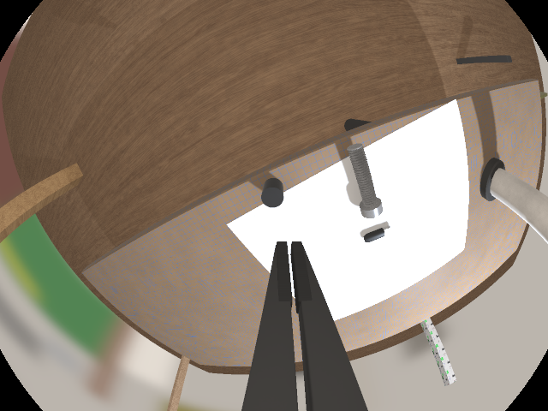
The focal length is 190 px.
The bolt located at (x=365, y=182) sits 0.21 m from the camera.
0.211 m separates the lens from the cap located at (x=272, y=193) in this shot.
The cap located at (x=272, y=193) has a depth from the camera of 0.211 m.
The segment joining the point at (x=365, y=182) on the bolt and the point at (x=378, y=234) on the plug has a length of 0.097 m.
